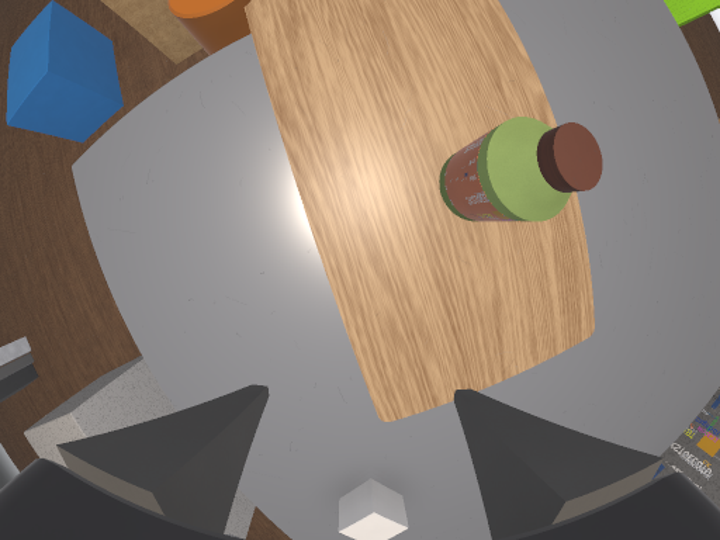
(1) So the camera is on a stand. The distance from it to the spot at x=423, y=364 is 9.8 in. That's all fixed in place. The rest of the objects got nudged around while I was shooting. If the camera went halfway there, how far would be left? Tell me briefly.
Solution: That comes to 4.9 in.
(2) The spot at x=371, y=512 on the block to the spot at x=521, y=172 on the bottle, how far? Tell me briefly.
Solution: Straight line: 11.5 in.
